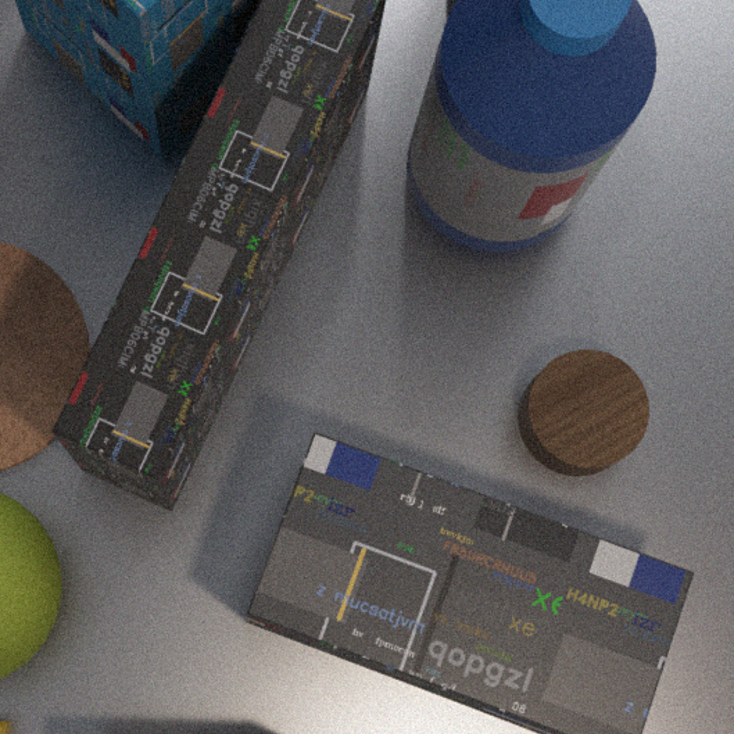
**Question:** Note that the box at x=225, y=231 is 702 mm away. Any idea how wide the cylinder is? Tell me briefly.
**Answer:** 64 mm

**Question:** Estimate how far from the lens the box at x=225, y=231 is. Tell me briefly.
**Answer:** Based on your figure, 702 mm.

